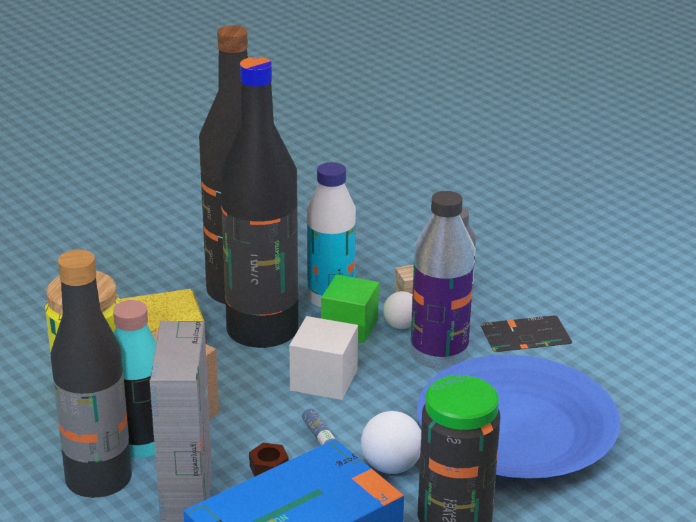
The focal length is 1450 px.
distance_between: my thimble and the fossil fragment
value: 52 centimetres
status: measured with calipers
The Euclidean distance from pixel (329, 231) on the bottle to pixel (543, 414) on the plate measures 29.7 centimetres.
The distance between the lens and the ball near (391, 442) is 129.3 centimetres.
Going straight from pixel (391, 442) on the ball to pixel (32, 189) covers 69.8 centimetres.
